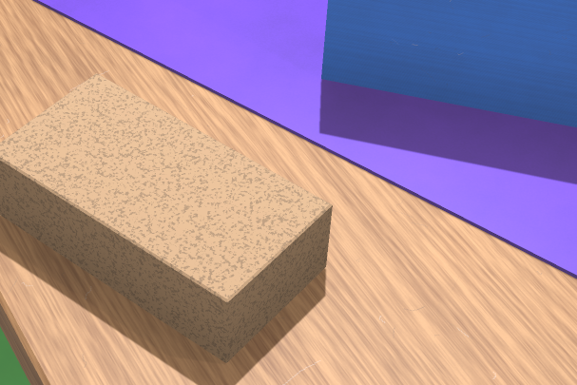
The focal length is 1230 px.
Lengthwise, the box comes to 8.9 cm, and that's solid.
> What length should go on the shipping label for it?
8.9 cm
